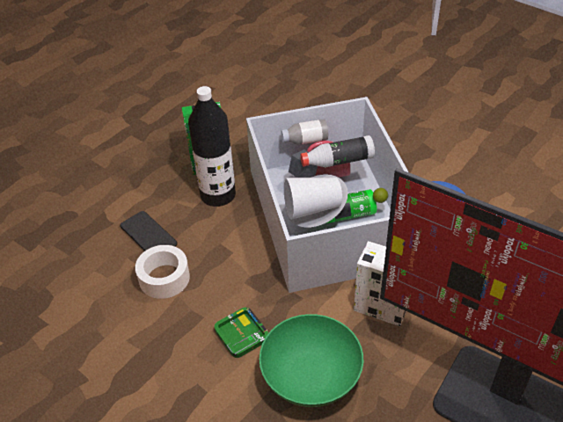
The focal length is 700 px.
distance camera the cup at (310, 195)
148.8 centimetres
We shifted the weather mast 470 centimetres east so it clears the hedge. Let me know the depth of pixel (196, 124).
151.8 centimetres
